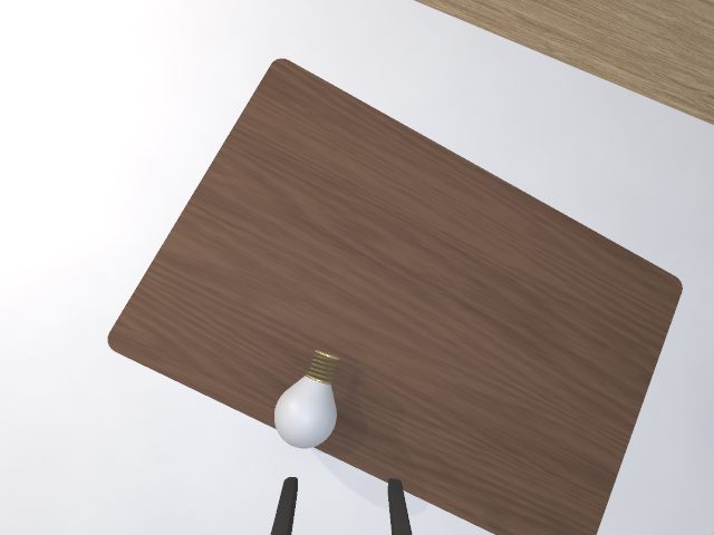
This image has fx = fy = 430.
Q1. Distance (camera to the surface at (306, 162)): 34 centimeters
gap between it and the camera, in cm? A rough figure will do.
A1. 34 centimeters.

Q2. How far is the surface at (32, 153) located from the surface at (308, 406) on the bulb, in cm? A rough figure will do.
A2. 27 centimeters.

